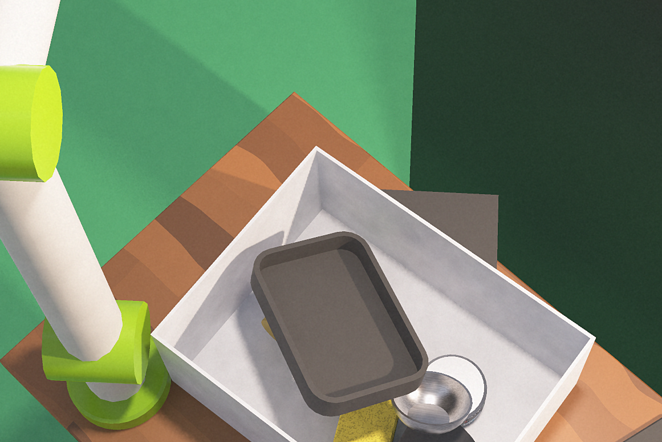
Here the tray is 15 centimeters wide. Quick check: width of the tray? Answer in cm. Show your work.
Physical size ≈ 15.0 cm, as given
Answer: 15.0 cm
